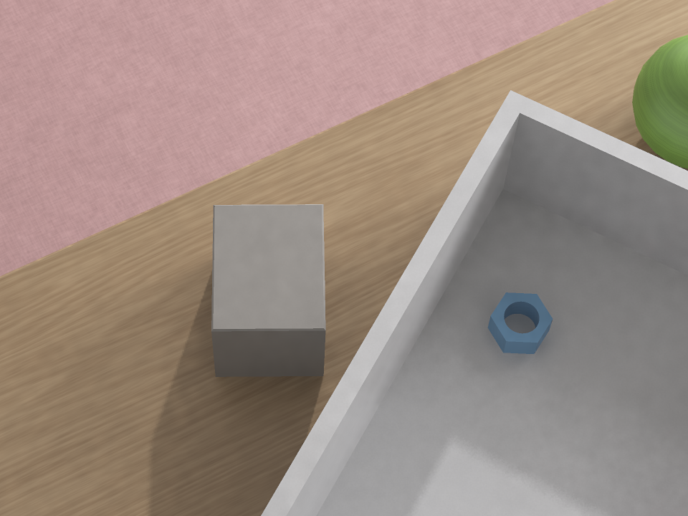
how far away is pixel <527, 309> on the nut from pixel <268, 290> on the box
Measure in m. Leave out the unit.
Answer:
0.132
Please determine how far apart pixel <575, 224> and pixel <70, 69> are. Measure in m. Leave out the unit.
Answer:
1.241
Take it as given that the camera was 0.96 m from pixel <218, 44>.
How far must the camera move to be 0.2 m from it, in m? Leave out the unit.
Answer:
0.76
